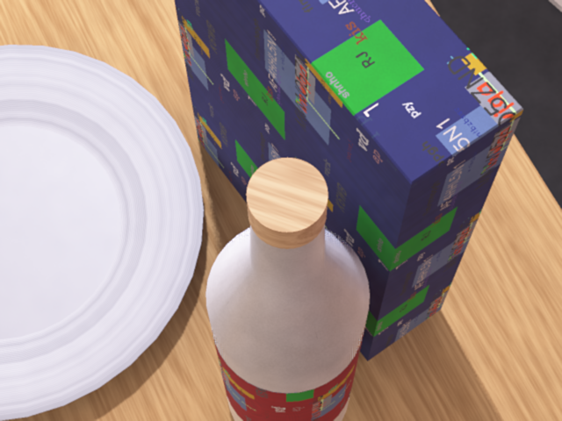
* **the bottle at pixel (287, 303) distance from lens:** 0.461 meters
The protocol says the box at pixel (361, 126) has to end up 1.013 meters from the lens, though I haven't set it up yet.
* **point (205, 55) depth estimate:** 0.603 meters
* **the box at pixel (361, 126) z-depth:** 0.451 meters
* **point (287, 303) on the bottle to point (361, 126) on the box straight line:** 0.08 meters
